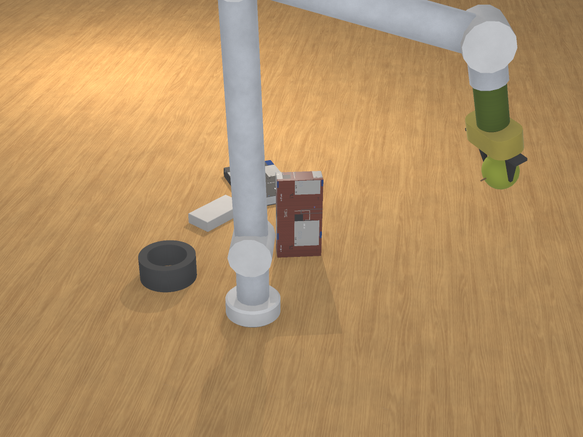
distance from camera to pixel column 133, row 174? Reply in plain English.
The depth of pixel column 133, row 174 is 1.99 meters.
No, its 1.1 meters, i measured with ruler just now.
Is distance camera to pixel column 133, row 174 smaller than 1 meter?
No.
